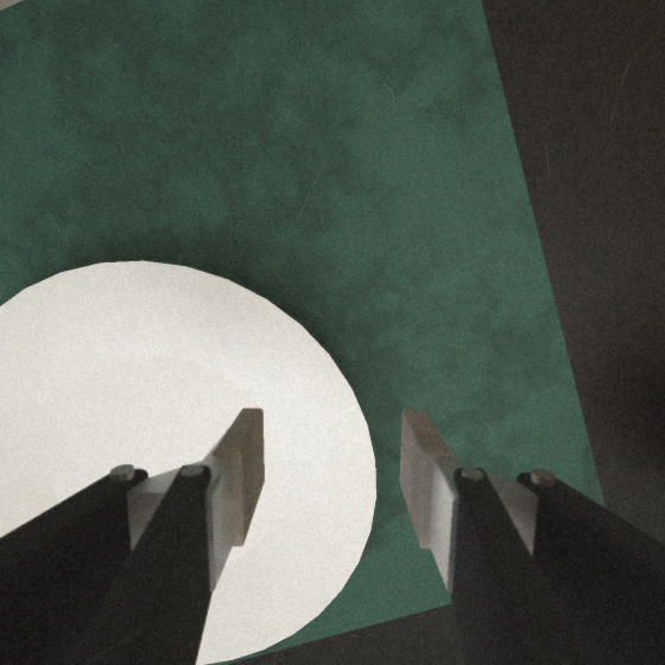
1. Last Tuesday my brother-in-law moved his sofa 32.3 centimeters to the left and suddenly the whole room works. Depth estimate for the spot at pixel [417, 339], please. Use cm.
19.9
